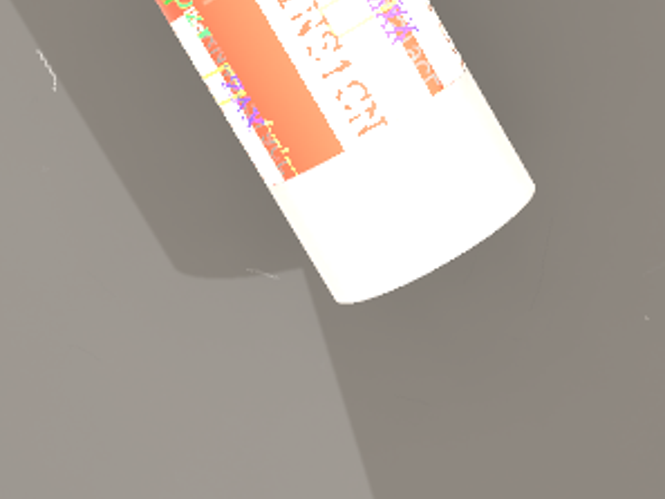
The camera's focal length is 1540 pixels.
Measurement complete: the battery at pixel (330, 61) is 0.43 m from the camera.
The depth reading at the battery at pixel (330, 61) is 0.43 m.
